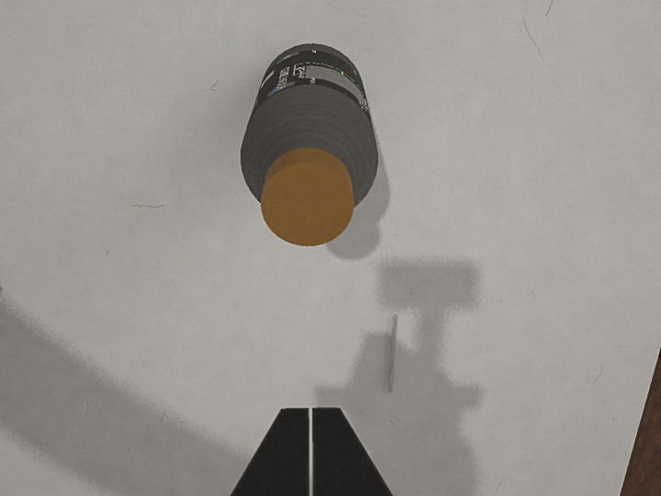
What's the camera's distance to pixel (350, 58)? The camera is 28.3 centimetres from pixel (350, 58).
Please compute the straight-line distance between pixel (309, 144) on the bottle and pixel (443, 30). About 12.2 centimetres.
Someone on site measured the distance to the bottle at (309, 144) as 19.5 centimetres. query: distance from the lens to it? The stated value is 19.5 centimetres.
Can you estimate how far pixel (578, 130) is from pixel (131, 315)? I get 27.6 centimetres.
